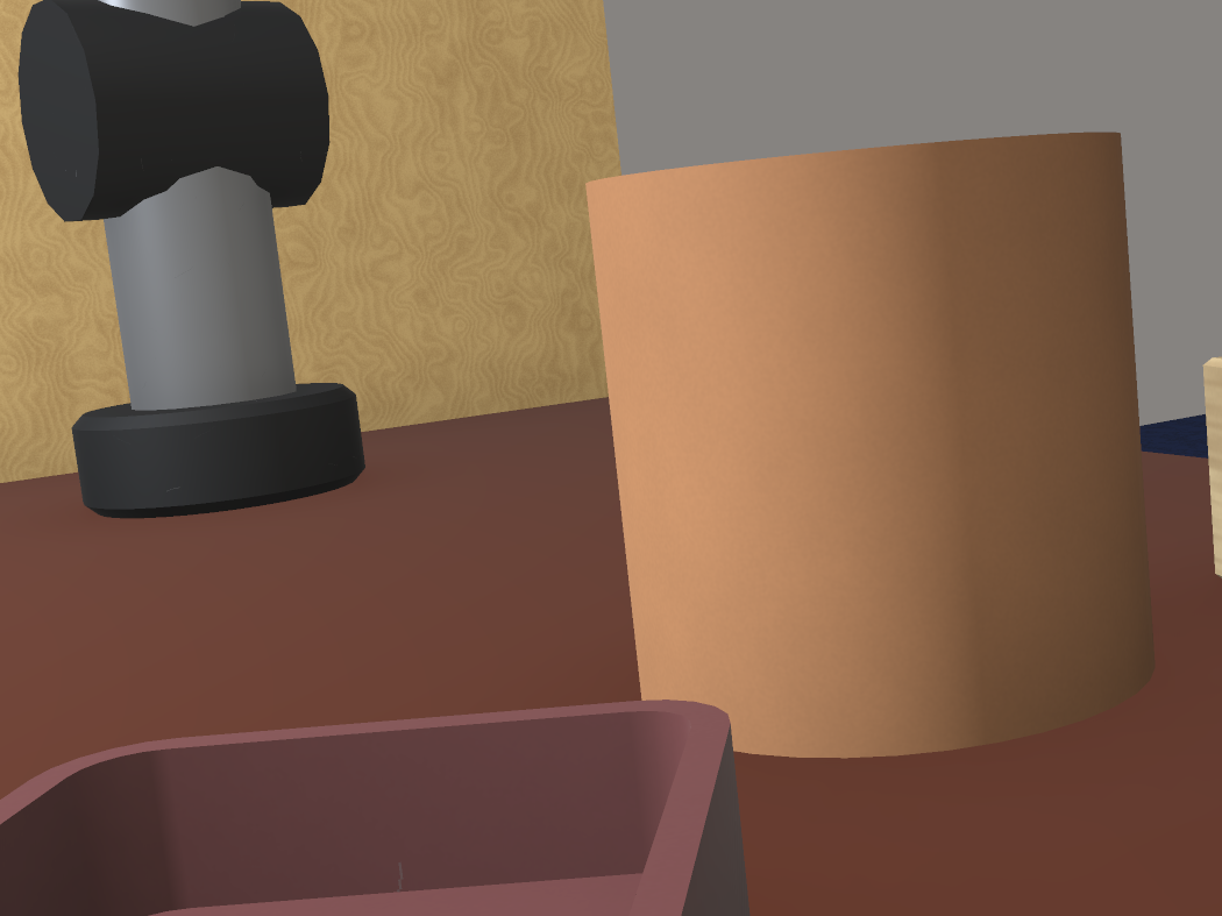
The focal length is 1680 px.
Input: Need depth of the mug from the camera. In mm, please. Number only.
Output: 243
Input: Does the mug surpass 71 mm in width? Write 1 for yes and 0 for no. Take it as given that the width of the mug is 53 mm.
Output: 0
